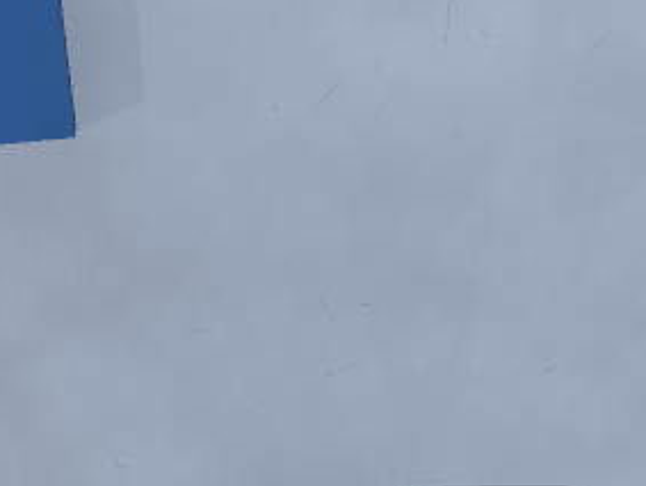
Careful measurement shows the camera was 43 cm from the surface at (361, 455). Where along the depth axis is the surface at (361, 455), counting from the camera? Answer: 43 cm.
